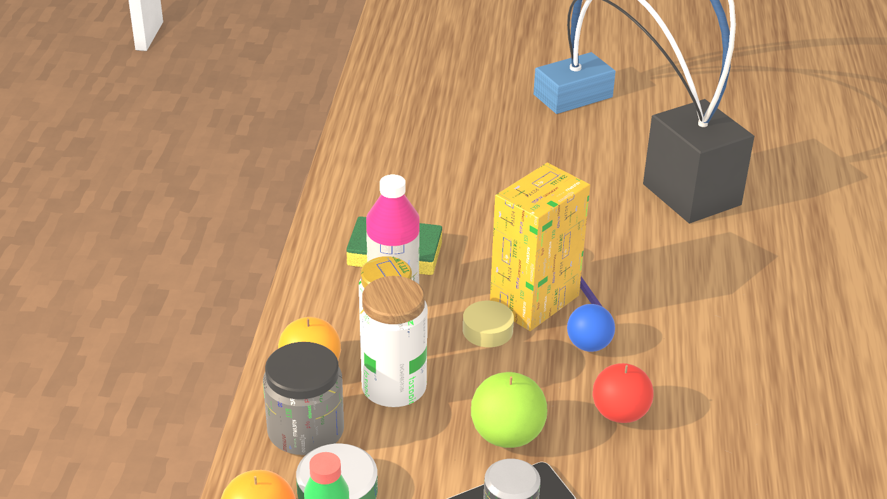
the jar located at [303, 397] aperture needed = 0.08m
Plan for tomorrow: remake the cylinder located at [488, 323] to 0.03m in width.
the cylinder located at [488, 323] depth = 1.64m
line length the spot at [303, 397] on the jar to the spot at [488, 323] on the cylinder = 0.29m
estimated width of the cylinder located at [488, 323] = 0.06m
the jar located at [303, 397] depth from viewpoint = 1.44m
